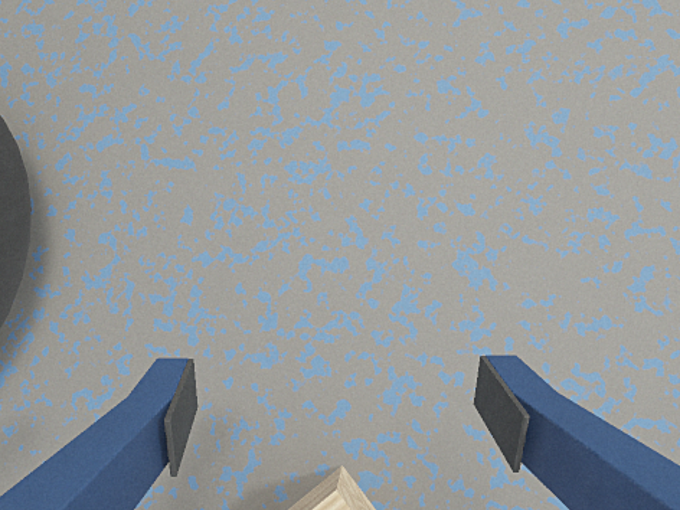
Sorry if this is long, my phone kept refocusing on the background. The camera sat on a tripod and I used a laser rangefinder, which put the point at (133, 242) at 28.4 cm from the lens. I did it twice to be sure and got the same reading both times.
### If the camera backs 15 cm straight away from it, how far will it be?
43.4 cm

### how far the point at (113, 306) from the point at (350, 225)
around 14.7 cm

